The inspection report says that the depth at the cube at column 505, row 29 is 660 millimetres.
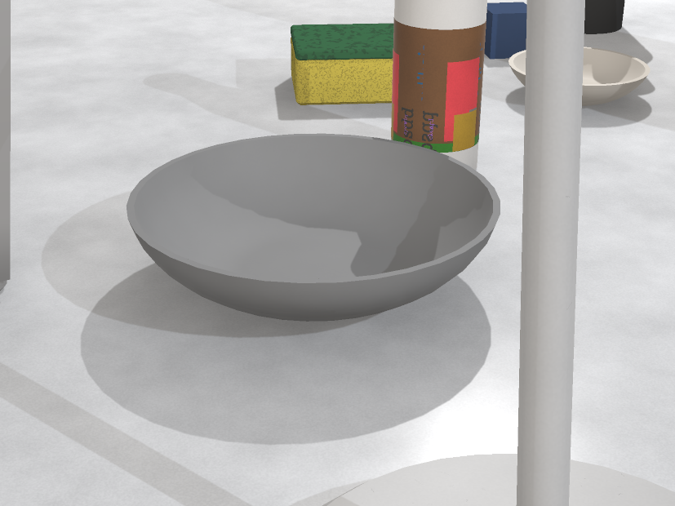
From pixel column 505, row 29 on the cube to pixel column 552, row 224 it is 481 millimetres.
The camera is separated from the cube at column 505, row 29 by 660 millimetres.
